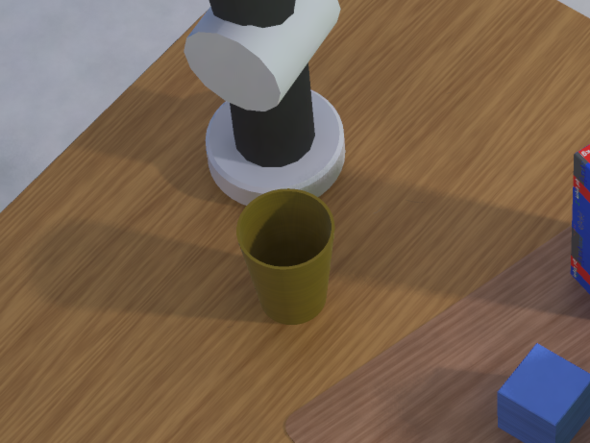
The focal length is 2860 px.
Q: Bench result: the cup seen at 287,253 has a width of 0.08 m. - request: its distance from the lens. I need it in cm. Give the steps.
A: Actual size = 8.0 cm (as stated)
Opposite edges: (243, 256), (331, 256)
Apparent size = 331 - 243 = 88 px
Depth = focal length · actual size / apparent size = 2860 · 8.0 / 88 = 260.0 cm
